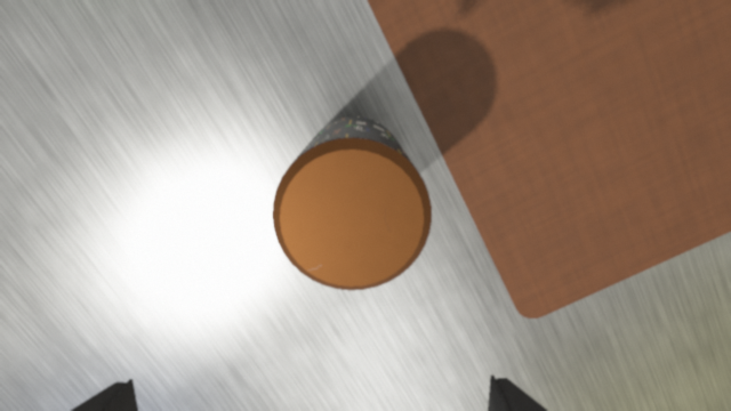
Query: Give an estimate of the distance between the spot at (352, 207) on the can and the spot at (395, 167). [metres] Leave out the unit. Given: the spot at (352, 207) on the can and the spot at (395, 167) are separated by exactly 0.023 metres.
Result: 0.023
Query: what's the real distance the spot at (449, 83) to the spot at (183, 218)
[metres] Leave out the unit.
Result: 0.2
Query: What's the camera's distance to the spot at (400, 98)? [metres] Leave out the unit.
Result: 0.268
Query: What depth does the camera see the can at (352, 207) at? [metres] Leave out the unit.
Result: 0.163
